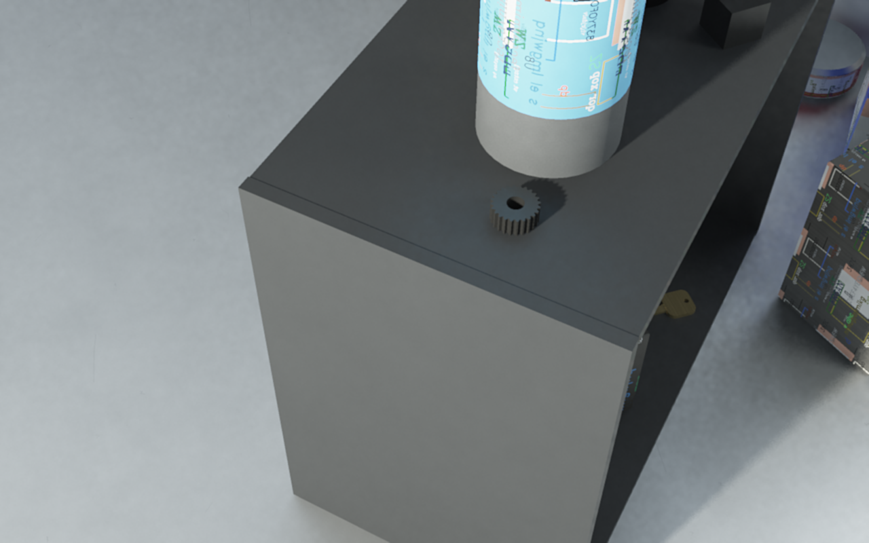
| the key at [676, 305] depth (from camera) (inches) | 35.6 |
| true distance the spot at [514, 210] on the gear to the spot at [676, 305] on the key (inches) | 15.3 |
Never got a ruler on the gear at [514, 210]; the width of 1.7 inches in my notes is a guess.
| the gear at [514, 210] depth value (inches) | 21.7 |
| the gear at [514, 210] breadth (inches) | 0.9 |
